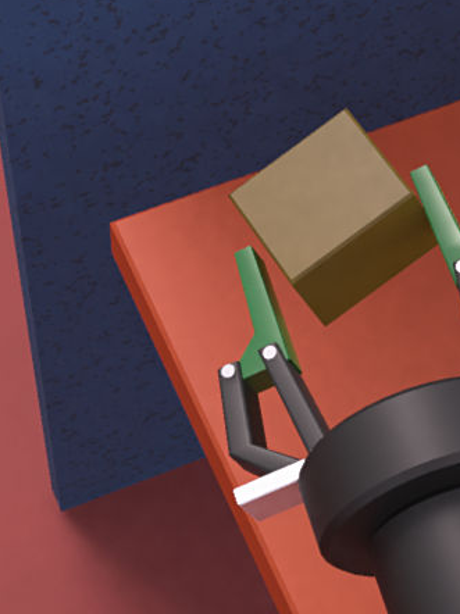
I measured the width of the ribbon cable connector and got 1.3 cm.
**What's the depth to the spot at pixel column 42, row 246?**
Approx. 113 cm.

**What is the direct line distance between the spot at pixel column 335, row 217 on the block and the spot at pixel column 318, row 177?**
Approx. 1.7 cm.

